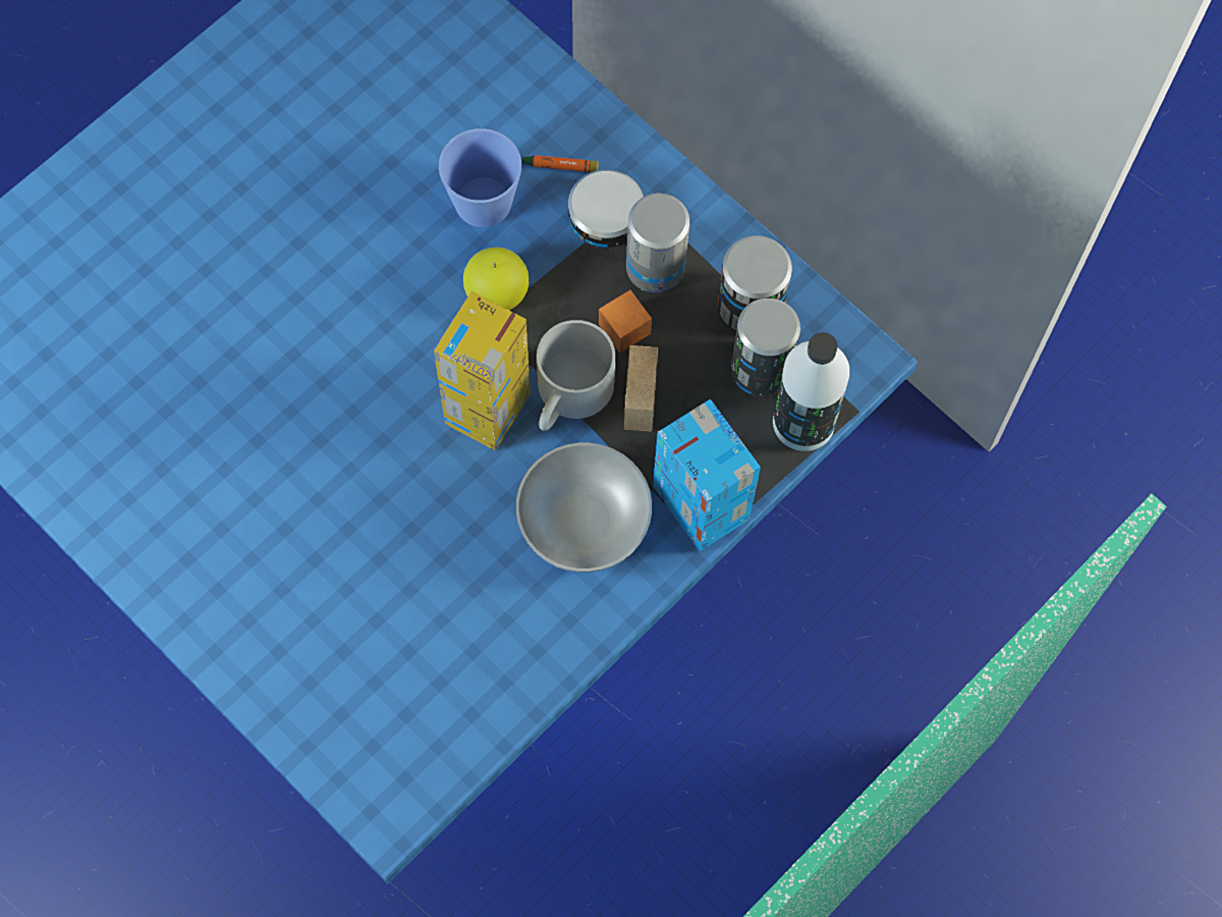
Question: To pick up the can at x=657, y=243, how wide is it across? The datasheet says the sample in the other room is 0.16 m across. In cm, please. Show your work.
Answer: Depth ≈ 244.7 cm
Edges: (628, 242), (687, 244)
Apparent span = sqrt((687 - 628)^2 + (244 - 242)^2) = 59 px
Focal length ≈ 2280 px
True span = depth * apparent span / focal length = 244.7 * 59 / 2280 = 6.3 cm
